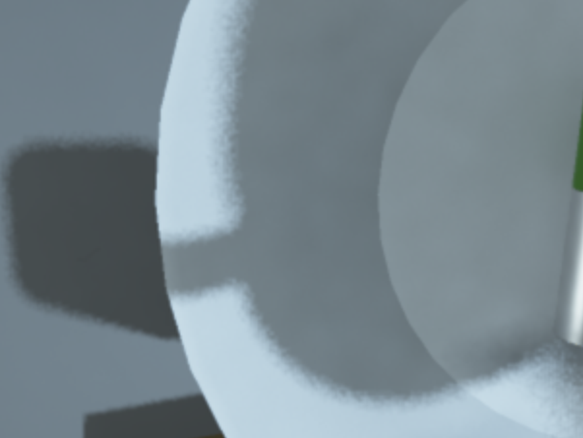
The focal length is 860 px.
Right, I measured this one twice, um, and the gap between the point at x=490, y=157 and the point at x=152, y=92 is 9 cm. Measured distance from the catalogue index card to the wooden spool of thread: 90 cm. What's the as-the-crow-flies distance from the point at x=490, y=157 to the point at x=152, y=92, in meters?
0.09 meters
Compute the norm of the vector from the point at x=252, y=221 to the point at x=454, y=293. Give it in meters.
0.058 meters
